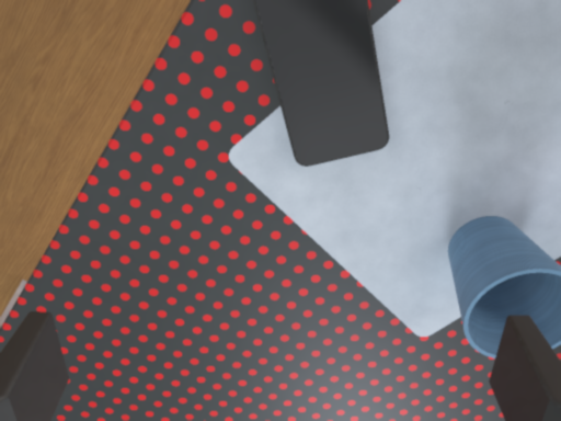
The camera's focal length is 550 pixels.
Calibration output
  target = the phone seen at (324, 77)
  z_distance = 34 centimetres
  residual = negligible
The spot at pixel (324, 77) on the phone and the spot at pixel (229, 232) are 13.6 centimetres apart.
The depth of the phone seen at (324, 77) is 34 centimetres.
